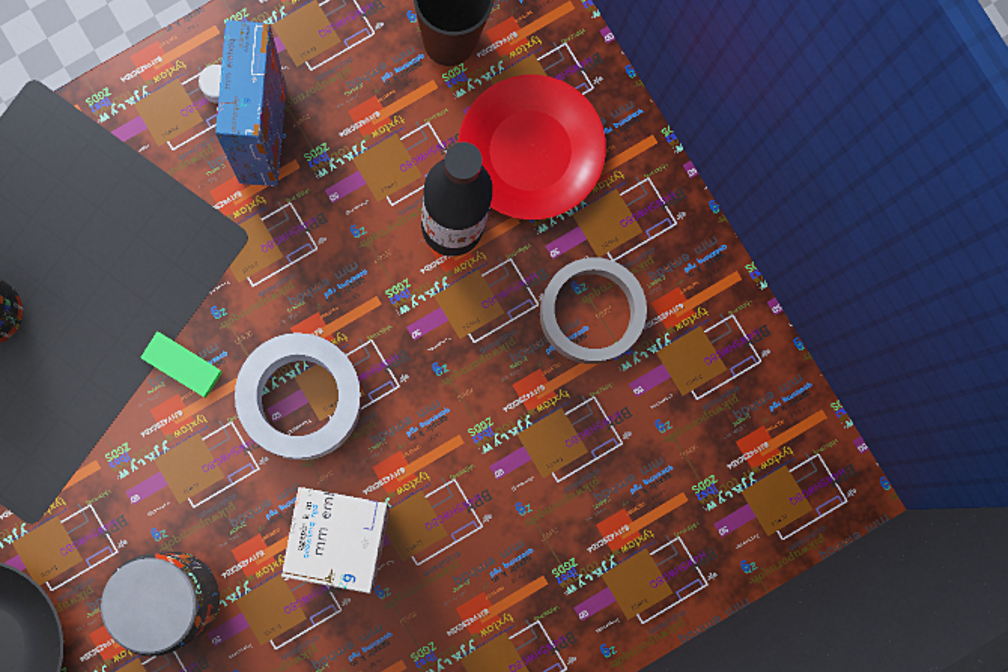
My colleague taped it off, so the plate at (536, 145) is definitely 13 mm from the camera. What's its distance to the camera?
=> 13 mm can't be right. It looks like about 1282 mm.
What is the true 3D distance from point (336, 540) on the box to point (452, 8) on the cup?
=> ~555 mm
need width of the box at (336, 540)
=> ~72 mm
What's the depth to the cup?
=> ~1274 mm
